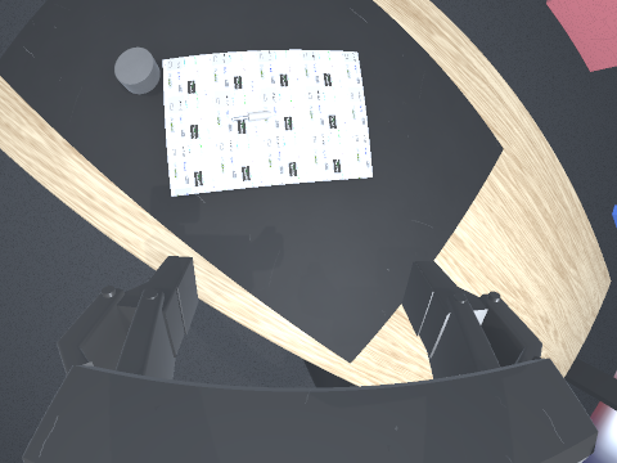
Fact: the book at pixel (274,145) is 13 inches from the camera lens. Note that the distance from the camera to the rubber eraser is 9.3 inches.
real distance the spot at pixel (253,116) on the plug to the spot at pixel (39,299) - 45.1 inches
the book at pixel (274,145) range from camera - 13 inches
